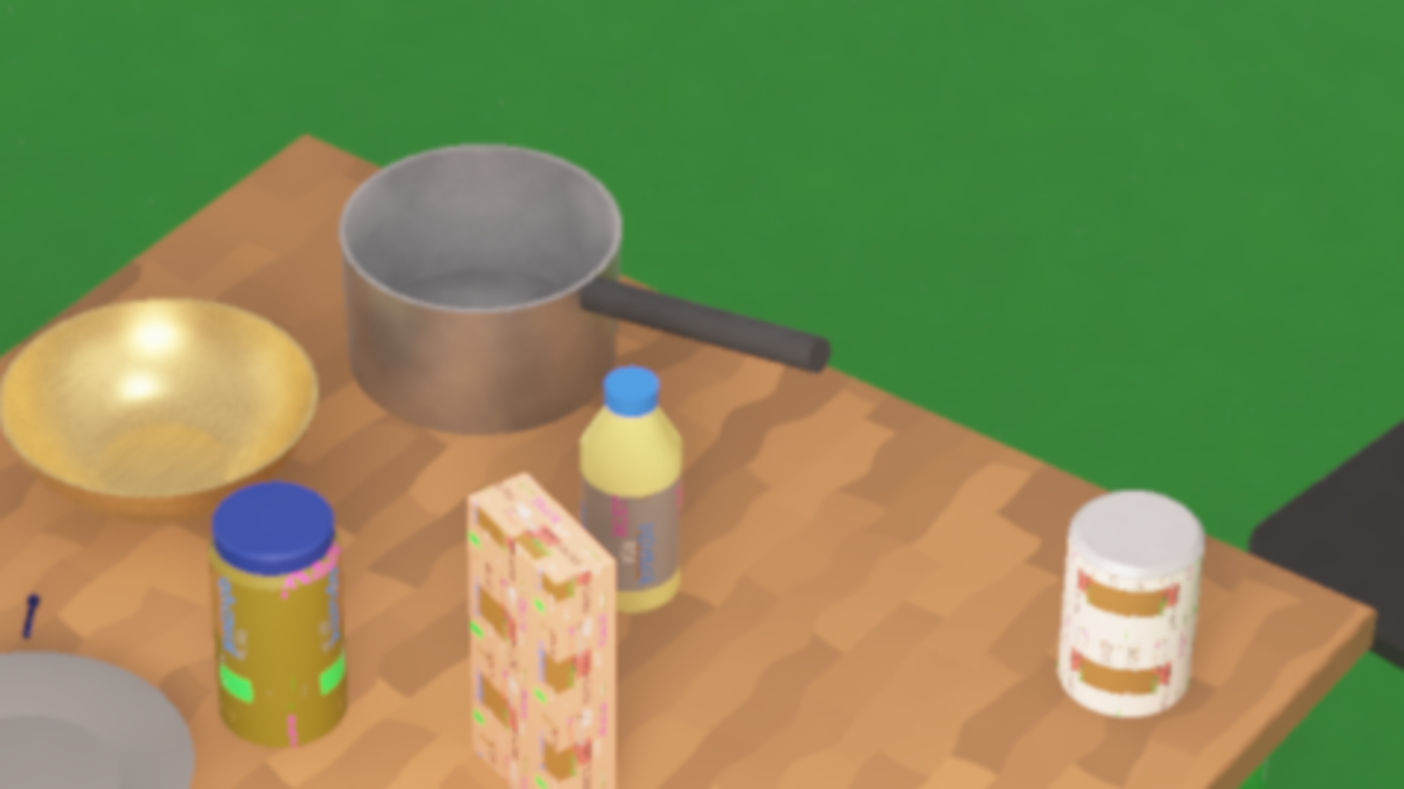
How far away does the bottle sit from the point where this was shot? 270 cm
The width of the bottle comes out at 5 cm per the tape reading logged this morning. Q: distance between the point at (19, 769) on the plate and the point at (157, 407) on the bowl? 29 cm
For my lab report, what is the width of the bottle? 5 cm
